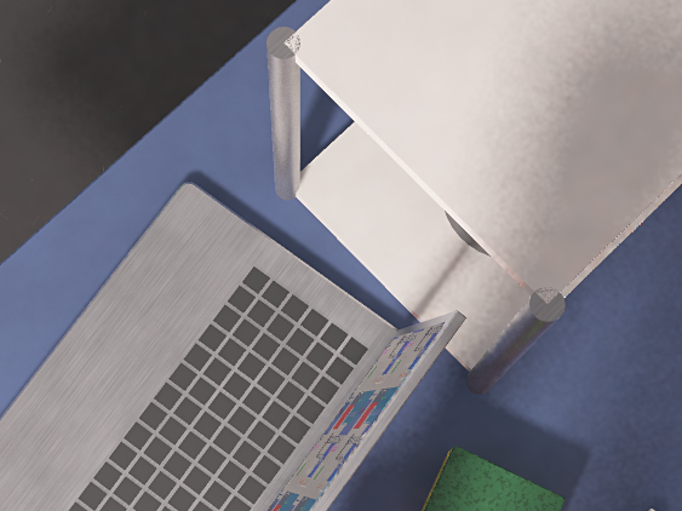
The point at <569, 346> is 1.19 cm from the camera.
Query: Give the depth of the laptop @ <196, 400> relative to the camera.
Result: 1.16 m
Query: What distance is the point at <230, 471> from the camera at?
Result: 1.15 m
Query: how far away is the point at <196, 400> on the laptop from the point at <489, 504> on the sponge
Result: 0.24 m
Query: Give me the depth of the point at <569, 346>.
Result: I think there's been a mix-up: it looks like 1.19 m, not 1.19 cm.
